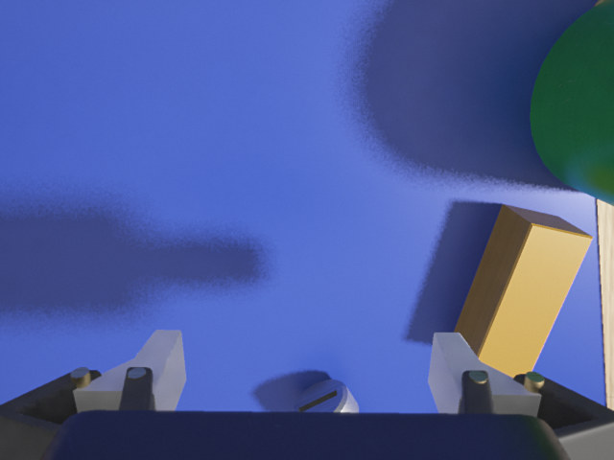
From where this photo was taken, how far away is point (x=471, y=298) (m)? ~0.22 m
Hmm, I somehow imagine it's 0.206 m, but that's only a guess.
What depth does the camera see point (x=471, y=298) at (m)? ~0.22 m
